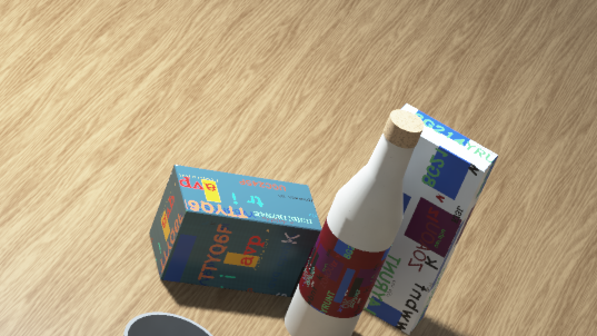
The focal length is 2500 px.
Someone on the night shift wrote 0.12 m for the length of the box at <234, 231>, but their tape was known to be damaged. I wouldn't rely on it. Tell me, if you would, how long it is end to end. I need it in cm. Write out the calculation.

Depth ≈ 217.4 cm
Endpoints: (153, 219), (314, 244)
Apparent size = √((314 - 153)² + (244 - 219)²) = 163 px
Physical size = depth × apparent size / focal length = 217.4 × 163 / 2500 = 14.2 cm
